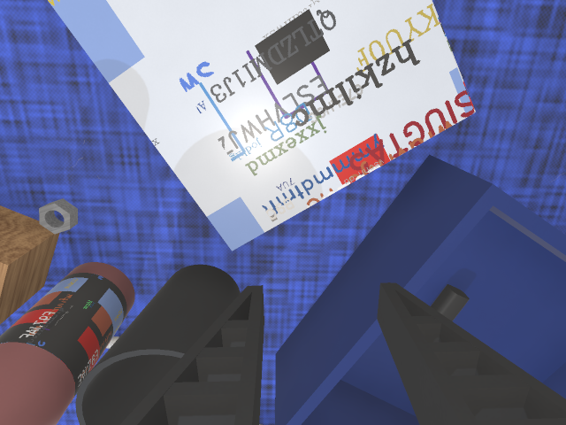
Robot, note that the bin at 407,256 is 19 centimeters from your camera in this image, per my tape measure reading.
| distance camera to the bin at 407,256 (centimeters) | 19 |
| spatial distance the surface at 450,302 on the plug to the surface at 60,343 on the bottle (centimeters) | 24.5 |
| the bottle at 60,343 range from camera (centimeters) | 18.2 |
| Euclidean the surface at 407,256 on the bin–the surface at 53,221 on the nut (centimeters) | 22.7 |
